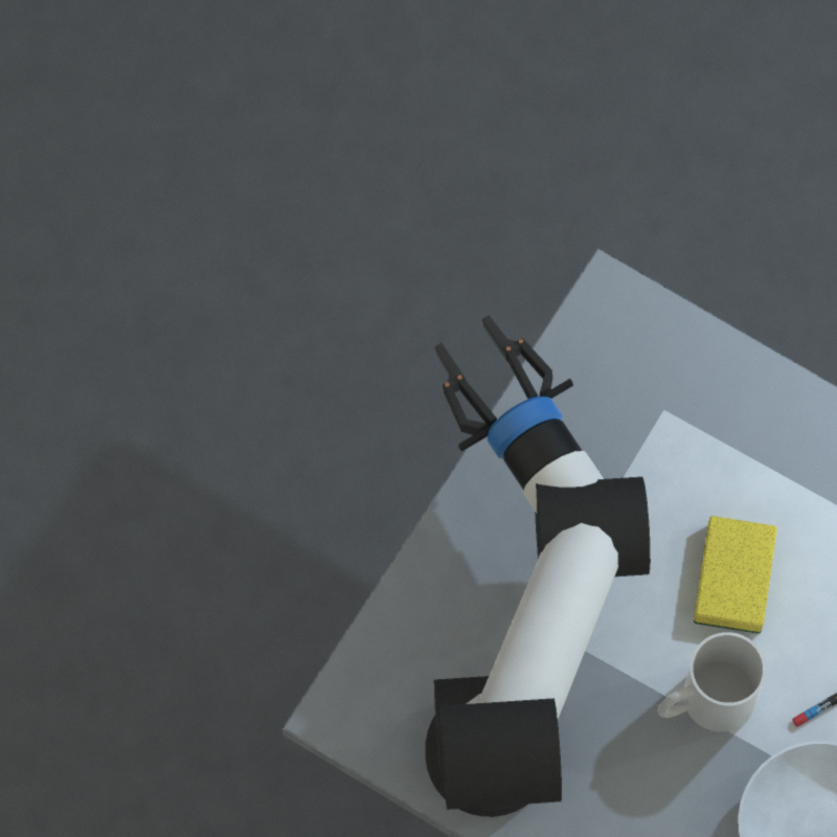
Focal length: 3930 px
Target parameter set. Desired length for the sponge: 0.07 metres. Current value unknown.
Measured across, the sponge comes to 0.07 metres.
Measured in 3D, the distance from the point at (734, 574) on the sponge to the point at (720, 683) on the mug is 0.11 metres.
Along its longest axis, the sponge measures 0.11 metres.
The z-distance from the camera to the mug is 4.05 metres.
